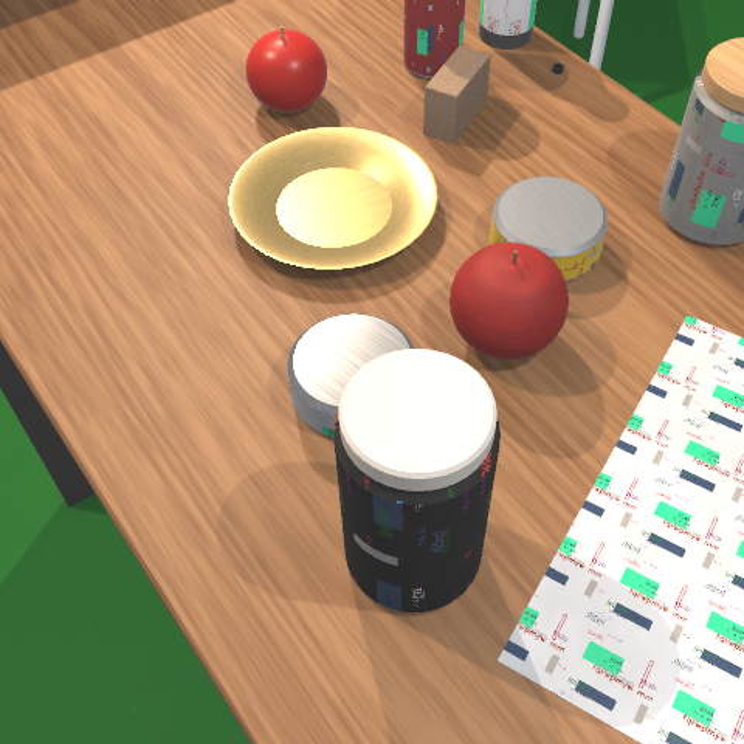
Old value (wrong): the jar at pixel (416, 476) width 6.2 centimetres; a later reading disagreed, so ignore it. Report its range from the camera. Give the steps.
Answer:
Physical span ≈ 7.5 cm
Endpoints: (338, 480), (493, 480)
Span in the image = 493 − 338 = 155 px
Focal length ≈ 930 px
Distance = focal length × physical span ÷ span in the image = 930 × 7.5 ÷ 155 = 45.0 cm
